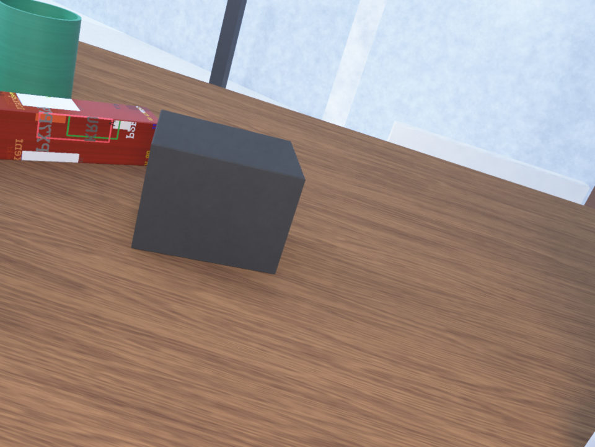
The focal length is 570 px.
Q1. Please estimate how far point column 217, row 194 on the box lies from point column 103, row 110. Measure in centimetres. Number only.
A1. 17.8

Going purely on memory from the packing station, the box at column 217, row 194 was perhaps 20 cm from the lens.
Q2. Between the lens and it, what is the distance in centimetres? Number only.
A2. 37

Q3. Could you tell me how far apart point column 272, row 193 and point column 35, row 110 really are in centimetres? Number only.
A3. 20.6

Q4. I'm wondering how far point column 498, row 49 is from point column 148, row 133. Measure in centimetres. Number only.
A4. 334.7

